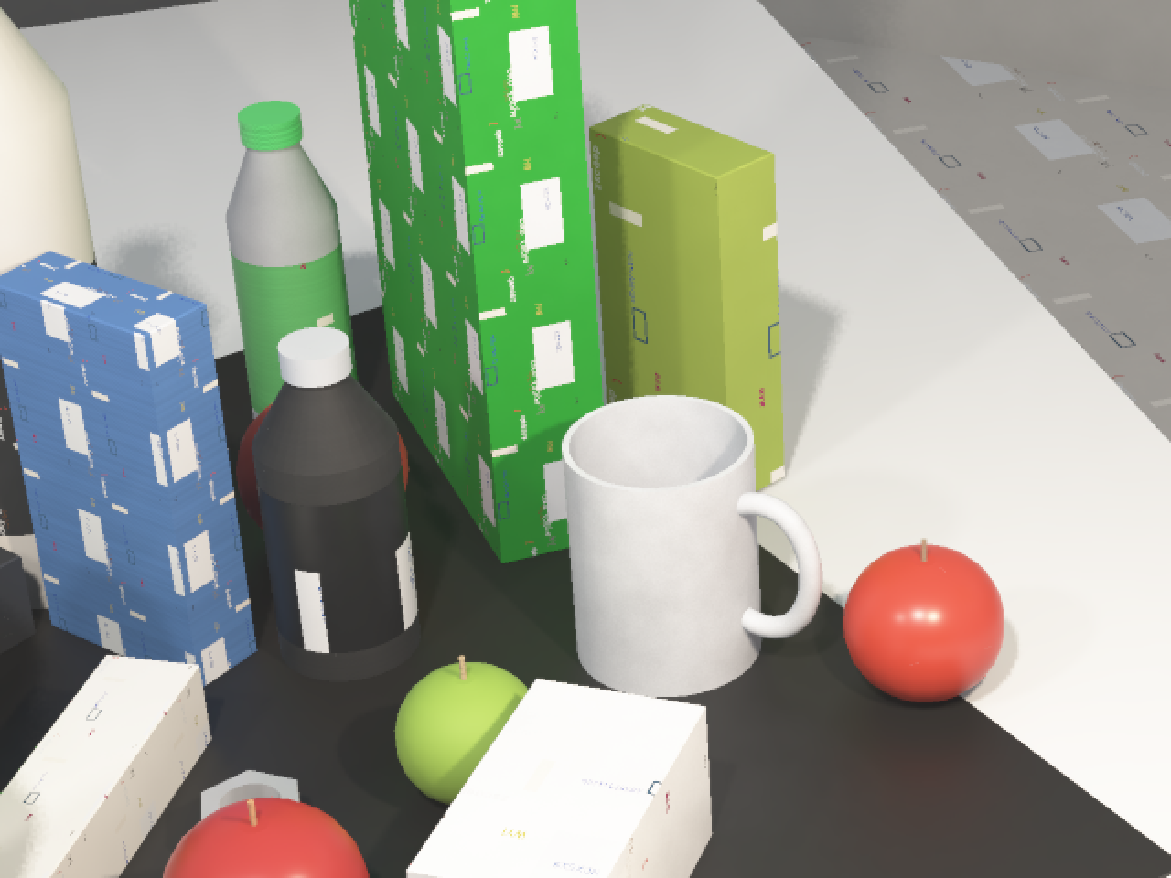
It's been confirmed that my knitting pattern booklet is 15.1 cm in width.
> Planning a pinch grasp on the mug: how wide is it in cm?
10.5
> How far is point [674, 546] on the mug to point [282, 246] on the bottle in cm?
29.9
